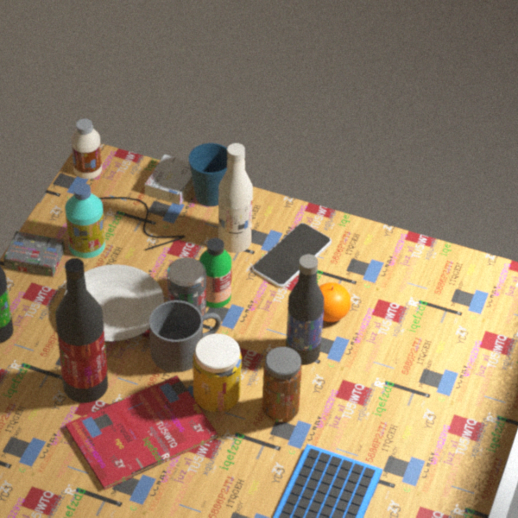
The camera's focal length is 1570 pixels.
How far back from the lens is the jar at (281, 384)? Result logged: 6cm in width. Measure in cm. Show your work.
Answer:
True span = 6.0 cm, as given
Endpoints: (262, 383), (299, 385)
Span in the image = sqrt((299 - 262)^2 + (385 - 383)^2) = 37 px
Distance = focal length * true span / span in the image = 1570 * 6.0 / 37 = 254.6 cm
